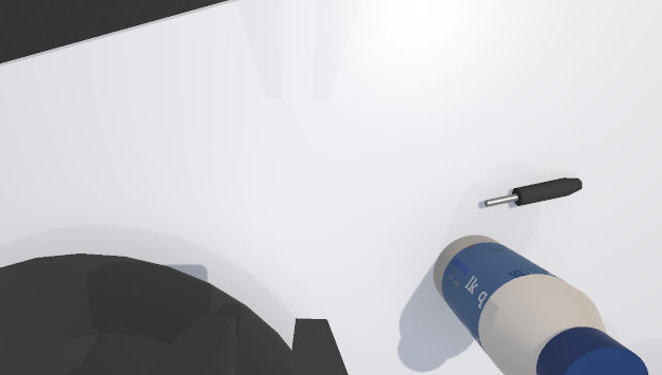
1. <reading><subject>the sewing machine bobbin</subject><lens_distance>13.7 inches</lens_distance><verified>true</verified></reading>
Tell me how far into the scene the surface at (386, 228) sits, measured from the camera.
Approximately 8.7 inches.
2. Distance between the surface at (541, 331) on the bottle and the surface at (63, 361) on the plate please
Looks like 10.1 inches.
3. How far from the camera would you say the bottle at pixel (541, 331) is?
5.5 inches from the camera.
